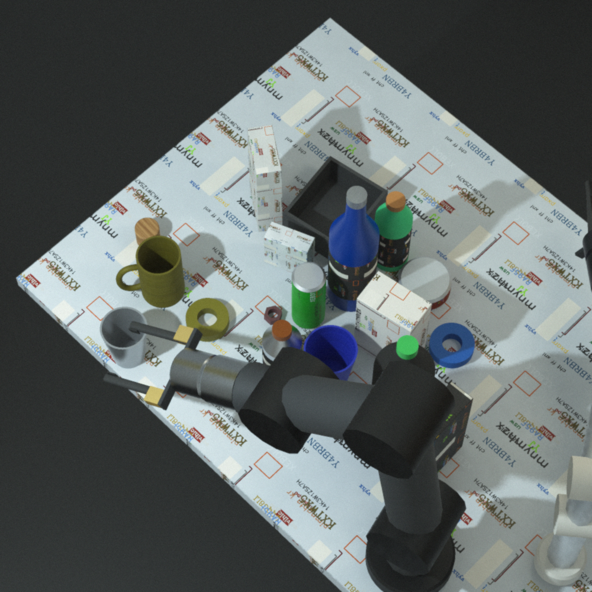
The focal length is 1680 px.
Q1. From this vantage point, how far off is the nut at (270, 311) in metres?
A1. Approximately 2.7m.

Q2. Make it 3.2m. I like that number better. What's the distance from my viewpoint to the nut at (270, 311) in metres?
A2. Approximately 2.7m.

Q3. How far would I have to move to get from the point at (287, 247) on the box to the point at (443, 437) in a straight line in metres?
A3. Approximately 0.4m.

